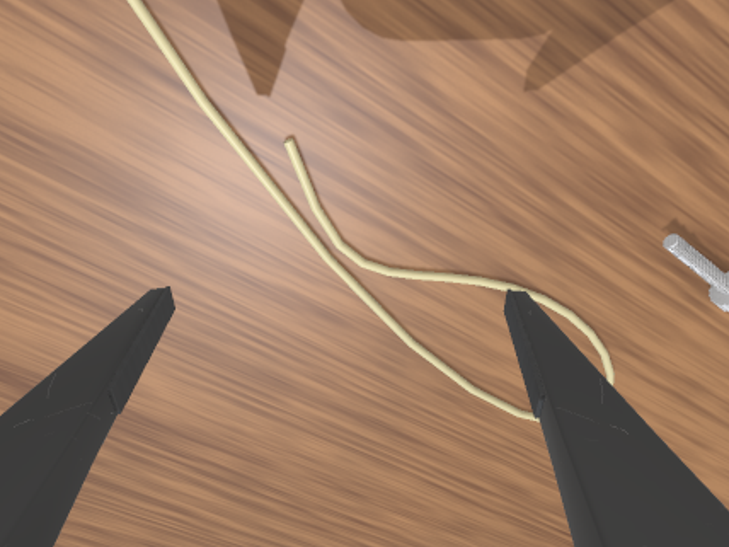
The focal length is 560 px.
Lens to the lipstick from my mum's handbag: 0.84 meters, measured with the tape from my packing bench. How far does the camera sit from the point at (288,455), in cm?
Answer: 26.1
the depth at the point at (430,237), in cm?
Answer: 19.7
